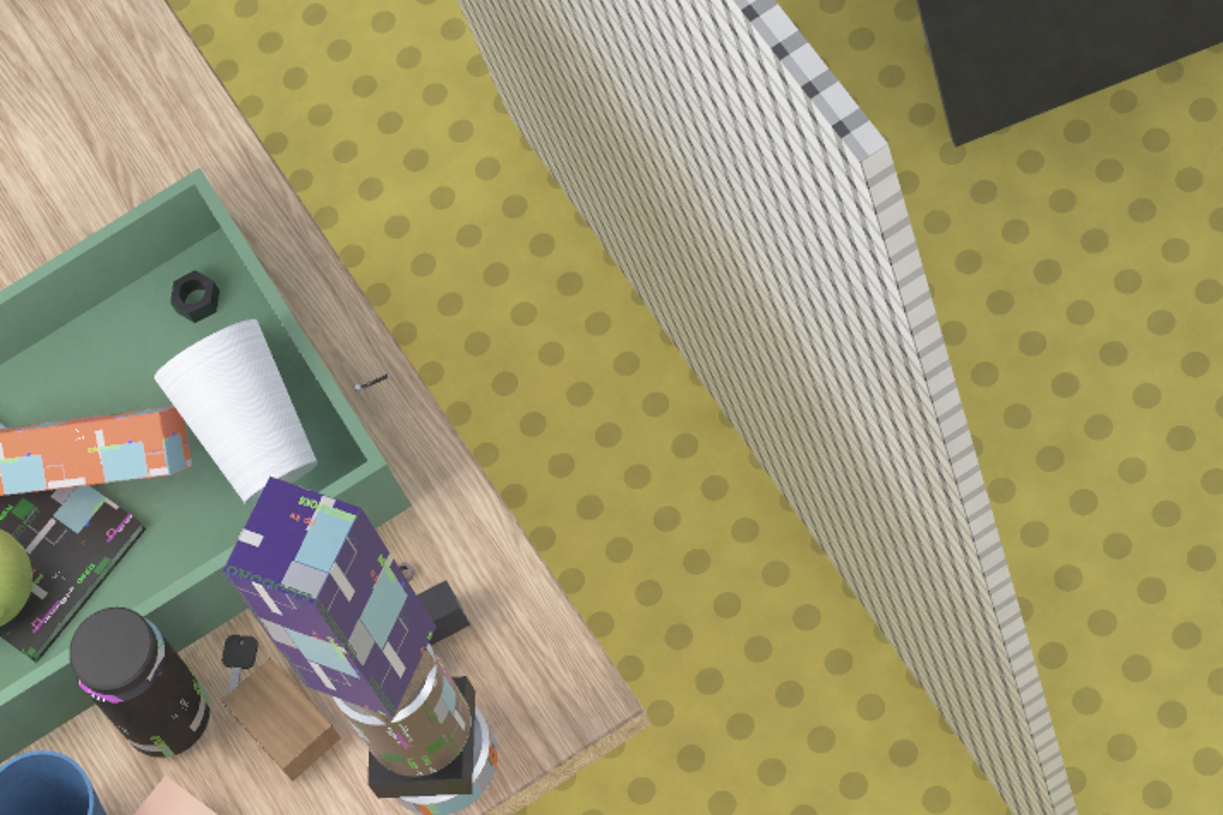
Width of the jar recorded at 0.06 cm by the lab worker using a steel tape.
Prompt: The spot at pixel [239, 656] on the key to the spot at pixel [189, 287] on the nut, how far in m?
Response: 0.31 meters

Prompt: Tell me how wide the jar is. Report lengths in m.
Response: 0.06 cm can't be right. It looks like about 0.06 meters.

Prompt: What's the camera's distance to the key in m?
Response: 2.85 meters

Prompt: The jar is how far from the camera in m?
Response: 2.72 meters

